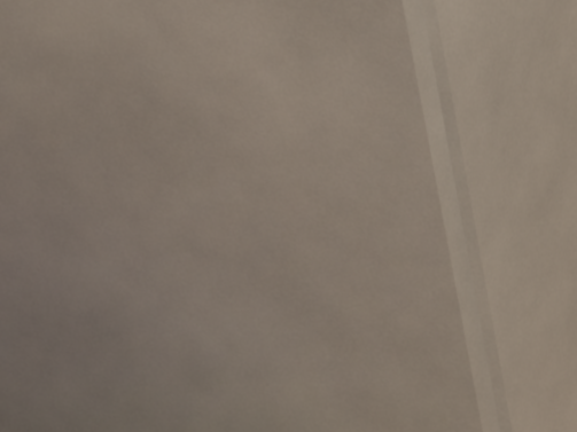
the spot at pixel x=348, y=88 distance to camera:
90 centimetres
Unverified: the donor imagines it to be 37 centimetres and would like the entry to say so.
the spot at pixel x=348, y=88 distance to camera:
90 centimetres
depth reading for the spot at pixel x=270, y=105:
91 centimetres
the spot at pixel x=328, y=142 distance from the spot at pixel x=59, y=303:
13 centimetres
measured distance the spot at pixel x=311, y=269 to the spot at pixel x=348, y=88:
7 centimetres
